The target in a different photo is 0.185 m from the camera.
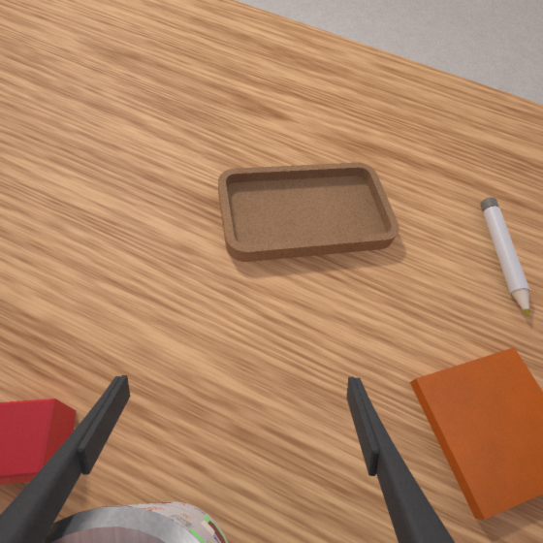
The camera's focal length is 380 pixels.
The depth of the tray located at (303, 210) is 0.301 m.
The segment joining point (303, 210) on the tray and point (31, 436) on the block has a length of 0.224 m.
